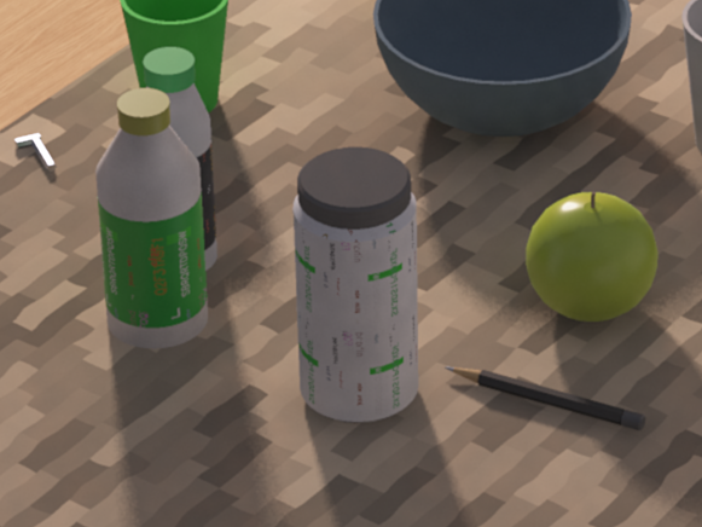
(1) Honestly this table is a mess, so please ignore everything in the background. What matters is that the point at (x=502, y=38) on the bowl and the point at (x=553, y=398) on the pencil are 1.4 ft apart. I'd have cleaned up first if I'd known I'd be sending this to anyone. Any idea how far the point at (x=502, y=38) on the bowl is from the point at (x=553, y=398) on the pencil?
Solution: 1.4 ft
